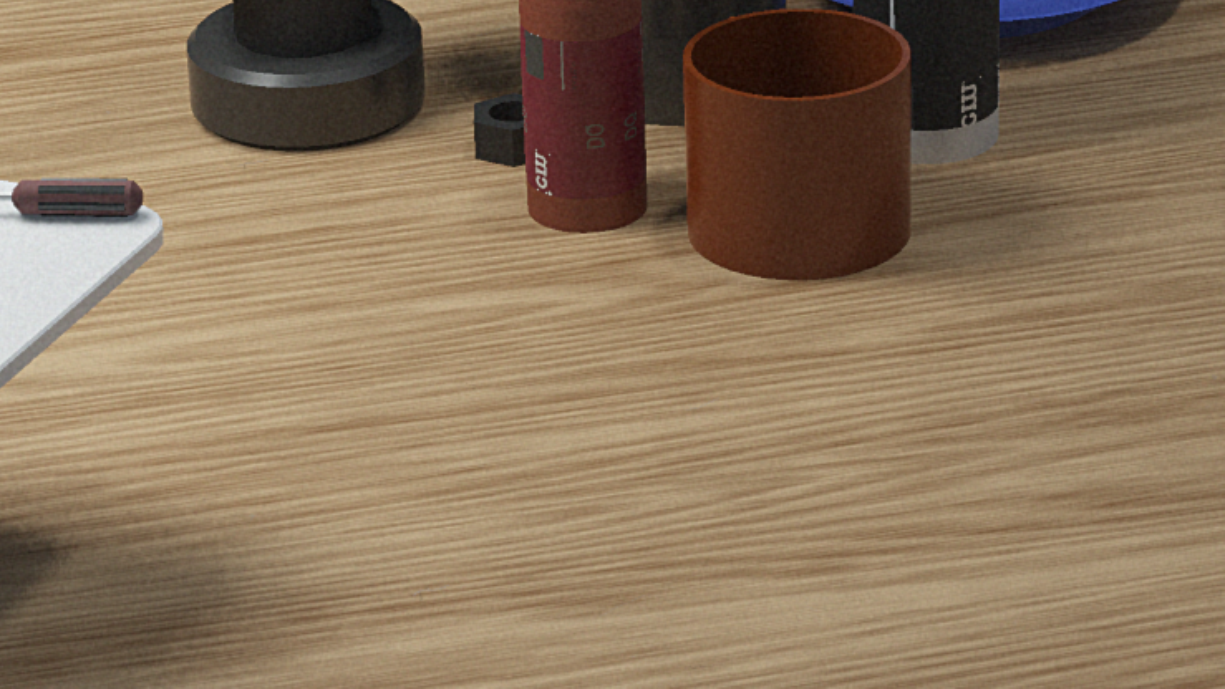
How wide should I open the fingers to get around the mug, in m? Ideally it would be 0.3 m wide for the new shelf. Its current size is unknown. 0.1
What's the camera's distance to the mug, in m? 1.7
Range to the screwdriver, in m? 1.6
